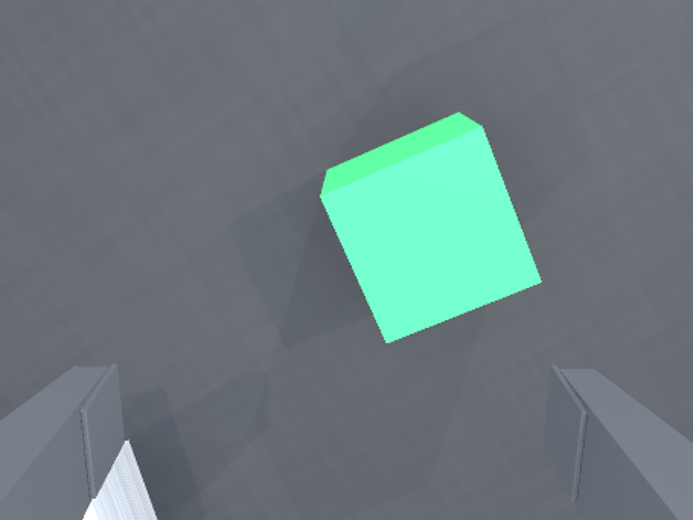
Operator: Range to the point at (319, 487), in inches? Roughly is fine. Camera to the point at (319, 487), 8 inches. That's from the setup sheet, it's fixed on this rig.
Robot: 8 inches.
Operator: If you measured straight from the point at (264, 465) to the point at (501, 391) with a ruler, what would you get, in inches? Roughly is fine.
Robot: 3 inches.
